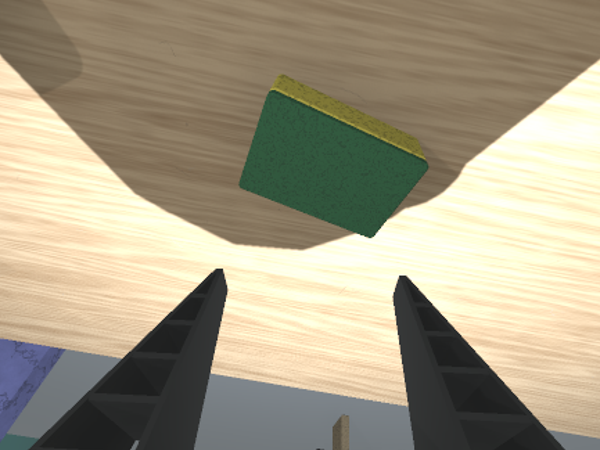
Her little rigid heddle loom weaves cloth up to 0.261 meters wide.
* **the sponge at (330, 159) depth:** 0.162 meters
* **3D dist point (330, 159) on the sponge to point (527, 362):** 0.342 meters
